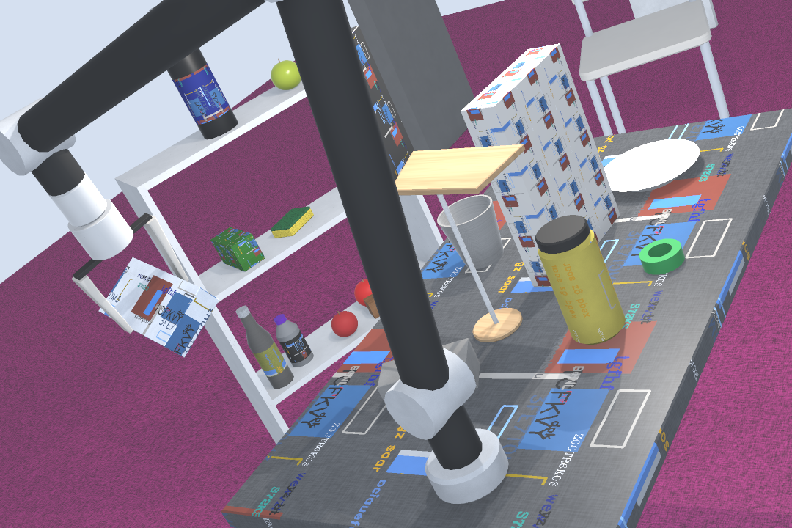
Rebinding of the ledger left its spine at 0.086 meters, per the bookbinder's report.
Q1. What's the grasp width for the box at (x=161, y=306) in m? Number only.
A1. 0.09

